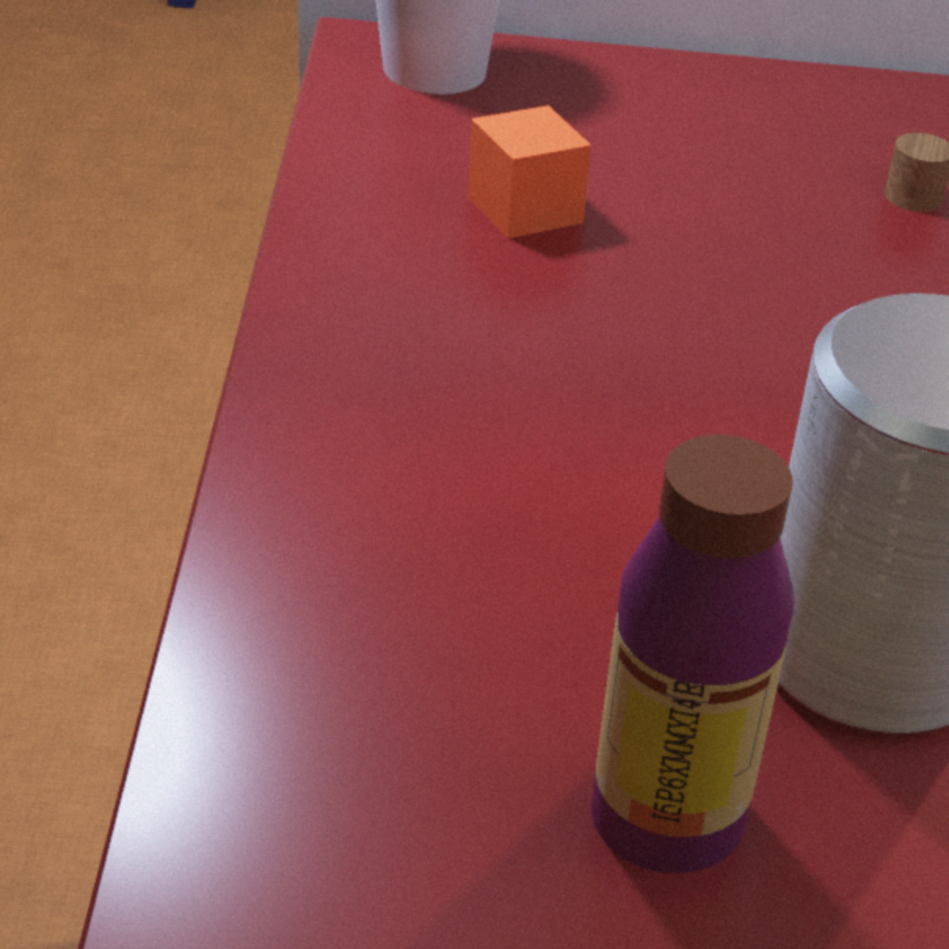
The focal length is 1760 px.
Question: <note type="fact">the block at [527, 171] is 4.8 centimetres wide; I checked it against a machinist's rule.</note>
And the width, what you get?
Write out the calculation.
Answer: Actual size = 4.8 cm (as stated)
Answer: 4.8 cm
